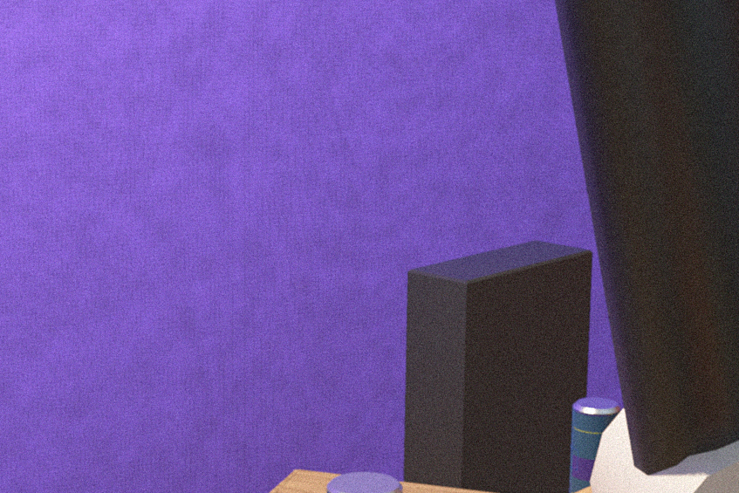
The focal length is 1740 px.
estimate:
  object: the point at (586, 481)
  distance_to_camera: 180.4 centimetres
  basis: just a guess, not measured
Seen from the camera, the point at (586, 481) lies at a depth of 191.9 centimetres.
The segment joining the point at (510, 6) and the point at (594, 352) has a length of 76.1 centimetres.
